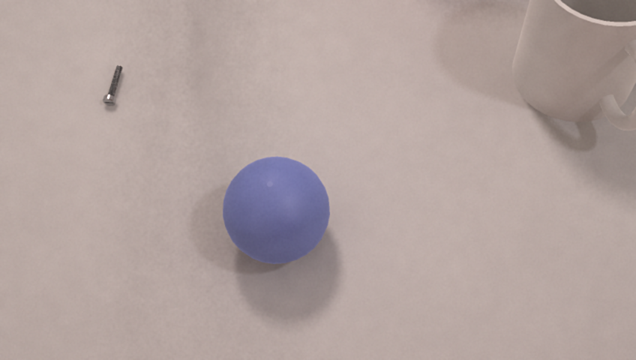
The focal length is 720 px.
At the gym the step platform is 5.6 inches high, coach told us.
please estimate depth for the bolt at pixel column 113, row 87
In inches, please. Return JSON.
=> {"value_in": 21.2}
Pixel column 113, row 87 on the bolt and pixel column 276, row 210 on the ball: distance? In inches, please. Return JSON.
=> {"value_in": 7.8}
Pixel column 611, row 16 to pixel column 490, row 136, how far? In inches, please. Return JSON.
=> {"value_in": 4.9}
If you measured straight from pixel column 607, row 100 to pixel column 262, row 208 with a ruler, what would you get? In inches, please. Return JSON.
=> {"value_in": 9.6}
